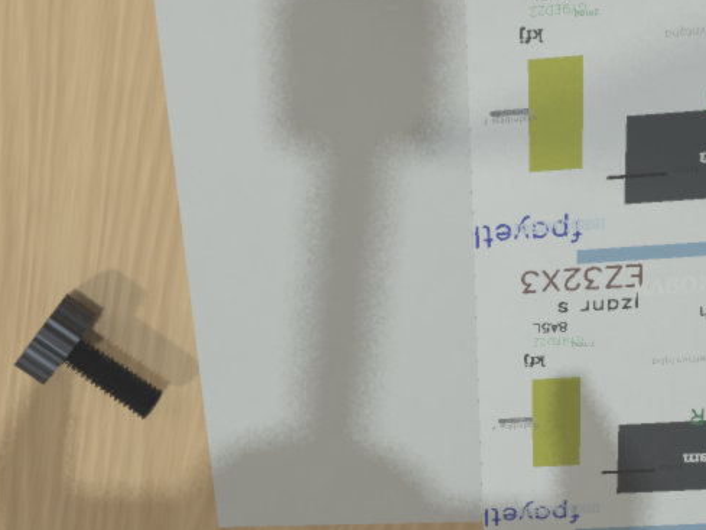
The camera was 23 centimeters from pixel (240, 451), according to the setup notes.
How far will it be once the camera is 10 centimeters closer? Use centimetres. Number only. 13
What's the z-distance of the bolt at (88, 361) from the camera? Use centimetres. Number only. 21
